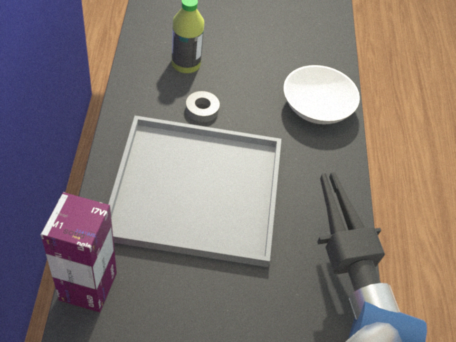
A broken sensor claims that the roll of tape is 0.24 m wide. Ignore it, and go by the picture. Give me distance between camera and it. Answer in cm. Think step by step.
Physical size ~ 6.4 cm
Opposite edges: (185, 106), (218, 106)
Size in pixels = 218 - 185 = 33 px
Focal length ~ 620 px
Distance from the camera = focal length * physical size / size in pixels = 620 * 6.4 / 33 = 120.2 cm
